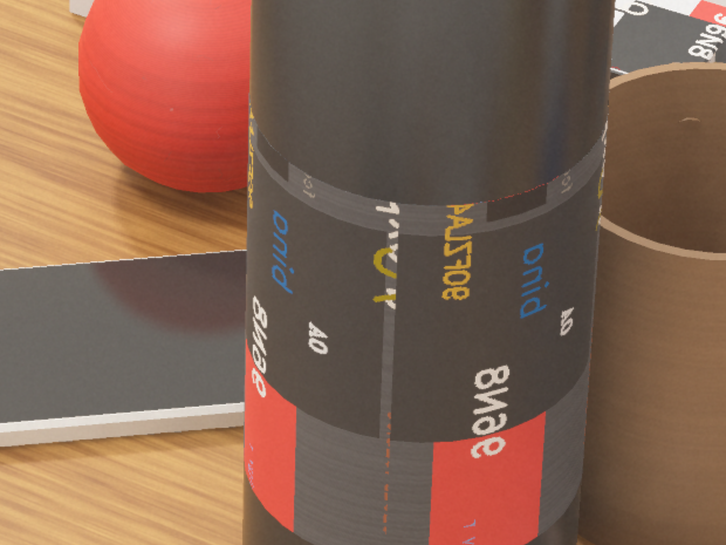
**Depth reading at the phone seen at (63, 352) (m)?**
Approx. 1.344 m

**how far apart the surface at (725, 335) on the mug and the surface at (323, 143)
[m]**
Approx. 0.14 m

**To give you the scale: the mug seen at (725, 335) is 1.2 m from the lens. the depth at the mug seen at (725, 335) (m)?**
1.2 m

